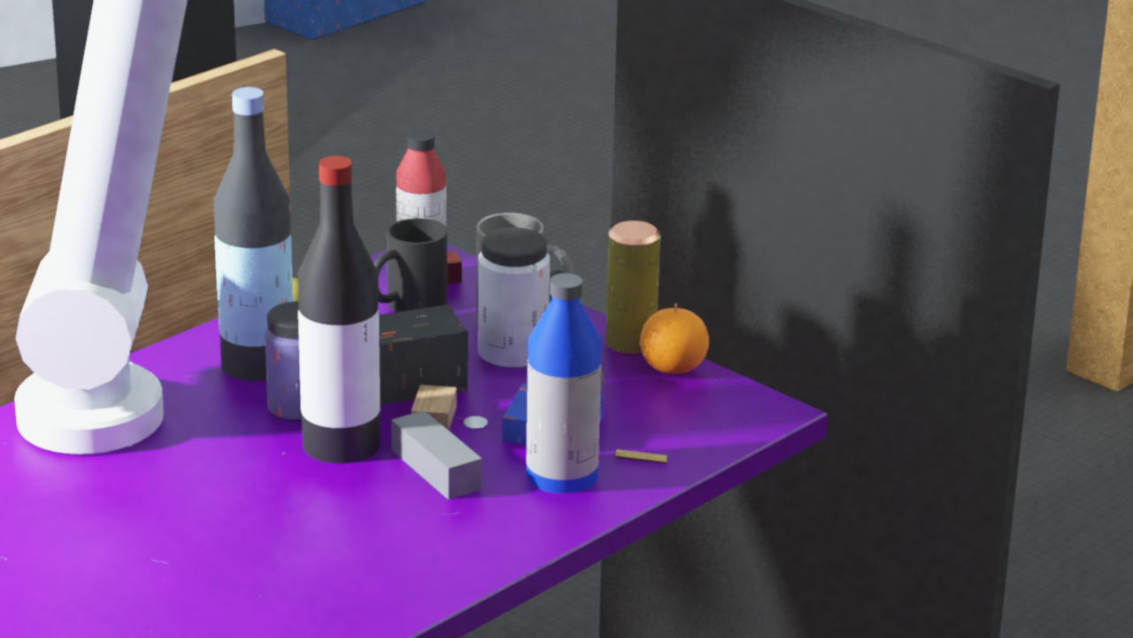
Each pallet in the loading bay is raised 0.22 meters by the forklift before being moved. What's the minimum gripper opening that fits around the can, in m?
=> Close to 0.05 meters.
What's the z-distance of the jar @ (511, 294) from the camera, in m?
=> 2.76 meters from the camera.
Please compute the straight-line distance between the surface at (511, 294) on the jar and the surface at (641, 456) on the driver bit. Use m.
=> Around 0.24 meters.
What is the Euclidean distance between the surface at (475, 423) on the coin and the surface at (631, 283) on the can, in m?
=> approx 0.23 meters
